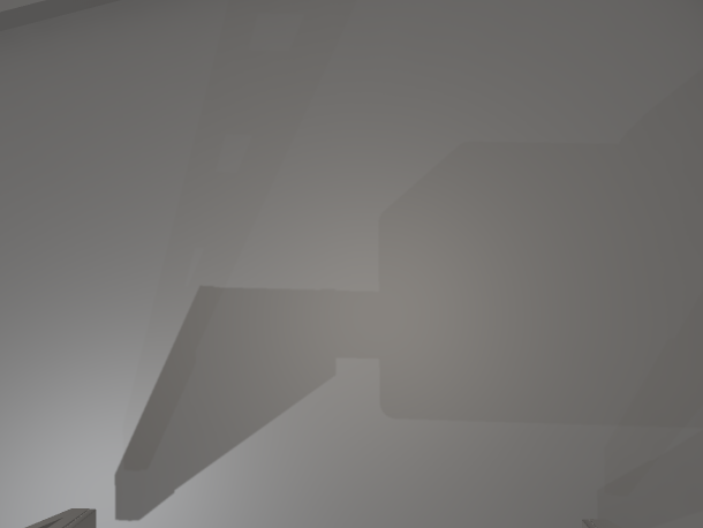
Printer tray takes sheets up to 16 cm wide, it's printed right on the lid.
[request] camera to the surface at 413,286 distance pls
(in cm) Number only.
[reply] 14.5
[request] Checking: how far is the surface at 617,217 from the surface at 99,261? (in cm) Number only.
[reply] 11.6
